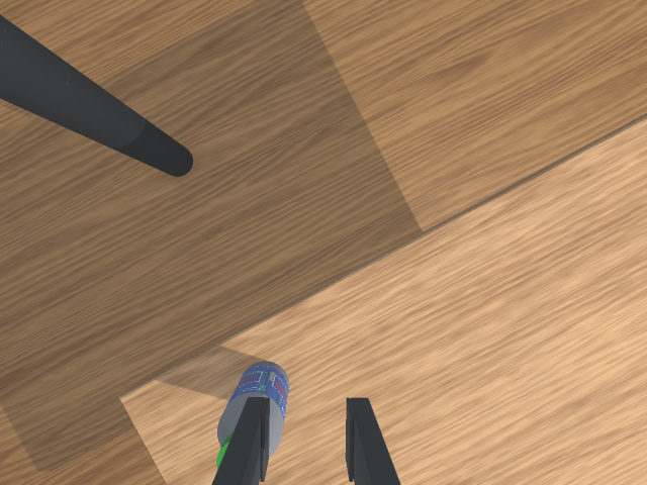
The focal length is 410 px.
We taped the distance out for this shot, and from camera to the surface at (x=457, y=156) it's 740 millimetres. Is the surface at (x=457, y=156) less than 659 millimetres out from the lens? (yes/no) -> no
